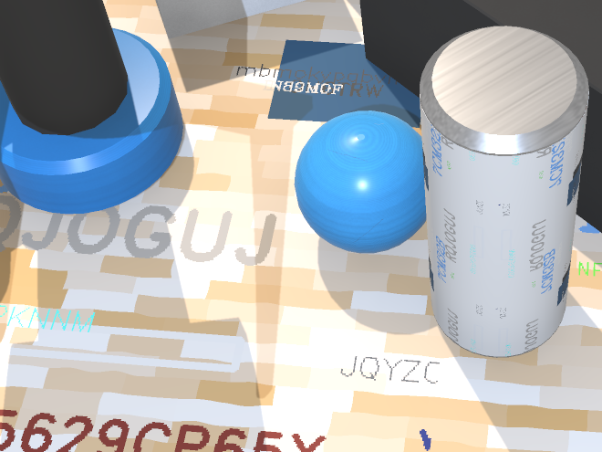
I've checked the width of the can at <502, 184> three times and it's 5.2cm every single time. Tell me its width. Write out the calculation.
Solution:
Real span ≈ 5.2 cm (given)
So the width is 5.2 cm.
